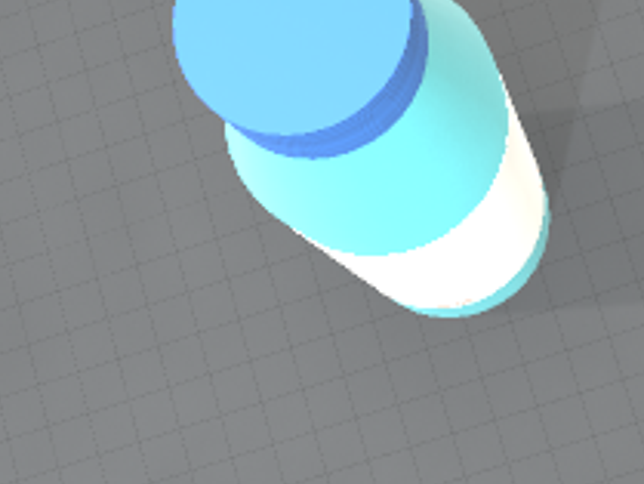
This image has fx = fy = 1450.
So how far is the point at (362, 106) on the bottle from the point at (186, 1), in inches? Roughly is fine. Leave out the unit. 1
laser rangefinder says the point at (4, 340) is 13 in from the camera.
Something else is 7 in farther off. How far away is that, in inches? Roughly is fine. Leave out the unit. 20
